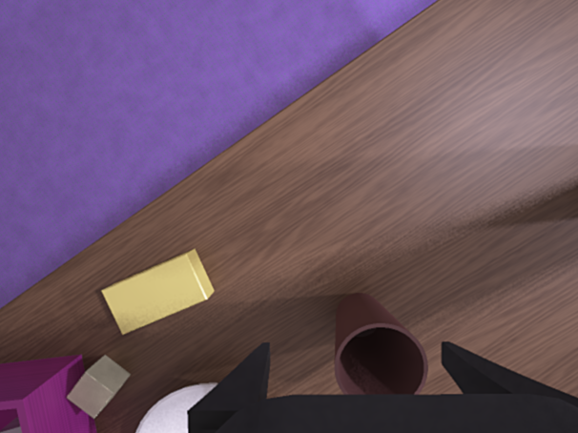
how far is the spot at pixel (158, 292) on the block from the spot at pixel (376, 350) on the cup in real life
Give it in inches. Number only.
8.9

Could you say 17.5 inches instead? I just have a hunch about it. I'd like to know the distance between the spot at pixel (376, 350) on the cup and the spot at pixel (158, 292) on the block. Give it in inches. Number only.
8.9

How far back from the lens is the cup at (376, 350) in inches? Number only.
13.5

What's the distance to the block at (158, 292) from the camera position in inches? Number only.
13.8

